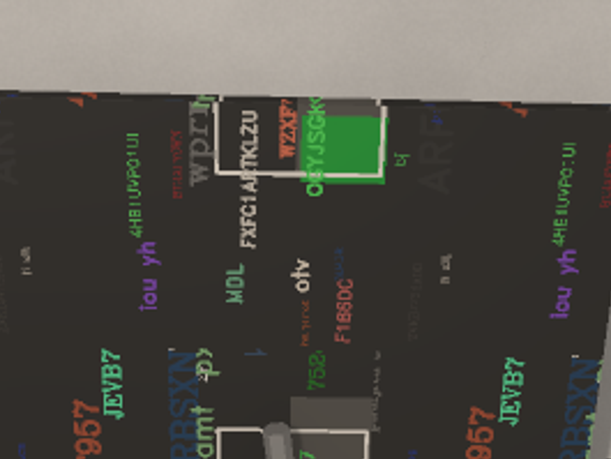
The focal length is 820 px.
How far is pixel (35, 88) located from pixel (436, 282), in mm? ~82 mm
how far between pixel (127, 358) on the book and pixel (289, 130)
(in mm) ~53 mm
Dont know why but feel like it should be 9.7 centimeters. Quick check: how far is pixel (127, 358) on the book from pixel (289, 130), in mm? ~53 mm
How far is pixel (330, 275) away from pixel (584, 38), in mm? ~63 mm
